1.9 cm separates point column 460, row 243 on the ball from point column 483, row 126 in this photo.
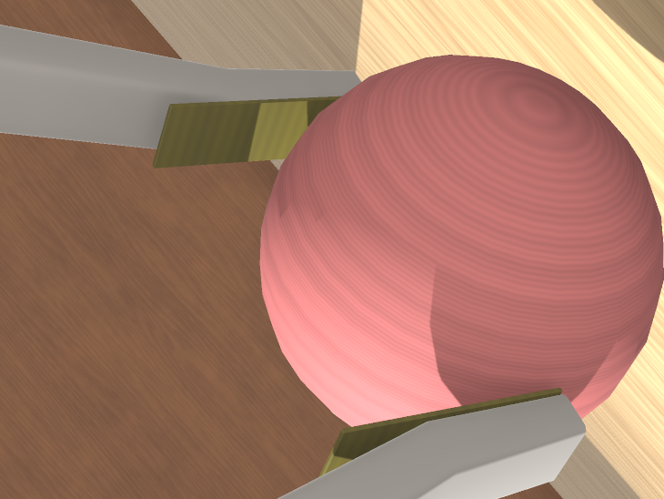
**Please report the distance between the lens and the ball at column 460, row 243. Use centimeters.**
20.4 cm

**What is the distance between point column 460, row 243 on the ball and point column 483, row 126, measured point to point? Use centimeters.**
1.9 cm

